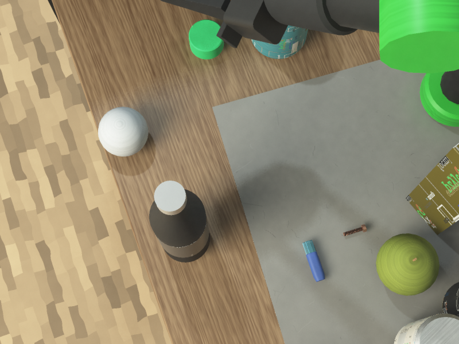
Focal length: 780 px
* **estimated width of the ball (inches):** 2.4
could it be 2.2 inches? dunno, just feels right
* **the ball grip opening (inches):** 2.4
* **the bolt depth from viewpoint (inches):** 37.4
